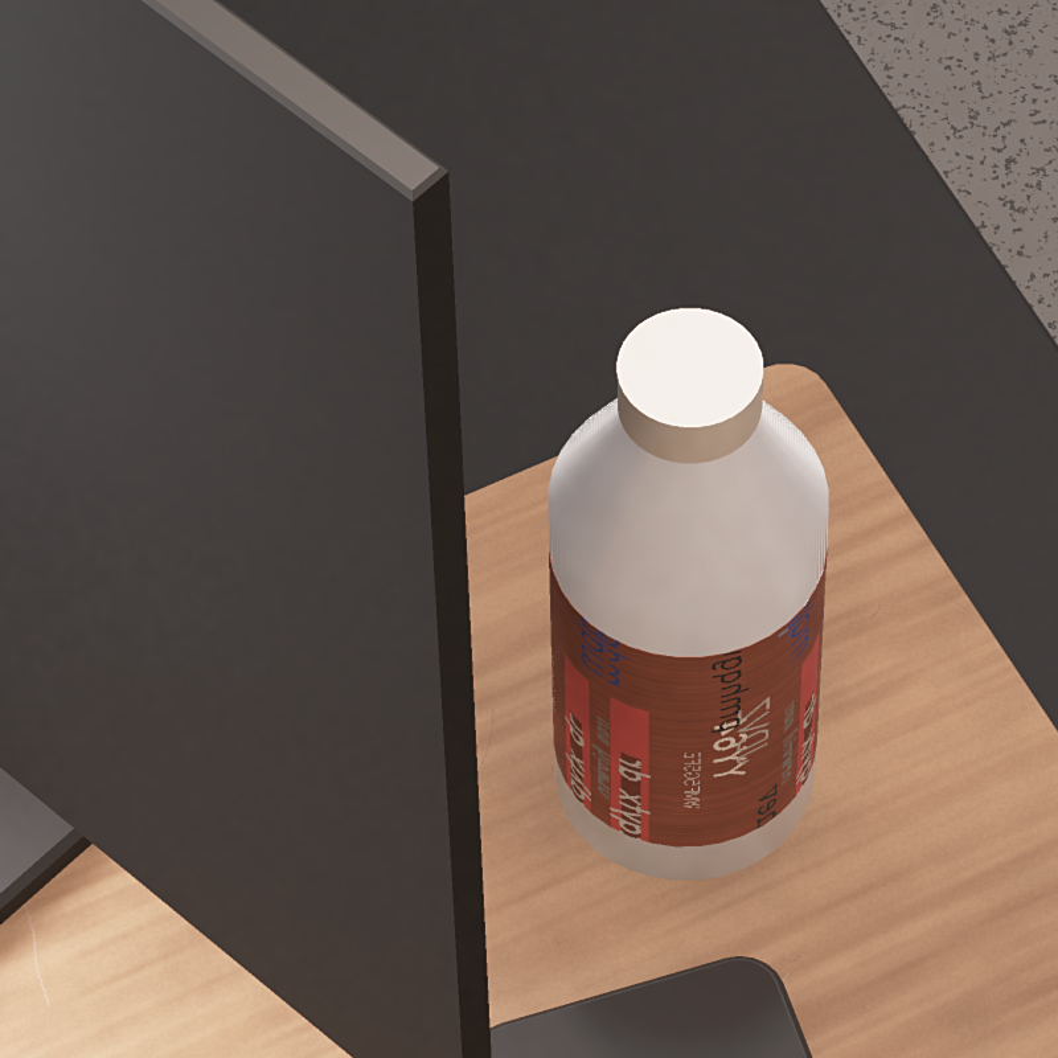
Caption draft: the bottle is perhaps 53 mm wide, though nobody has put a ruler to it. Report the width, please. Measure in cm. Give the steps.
Distance ≈ 113.9 cm
Edge pixels: (550, 594), (824, 594)
Size in pixels = 824 - 550 = 274 px
Focal length ≈ 5340 px
Real size = distance · size in pixels / focal length = 113.9 · 274 / 5340 = 5.8 cm
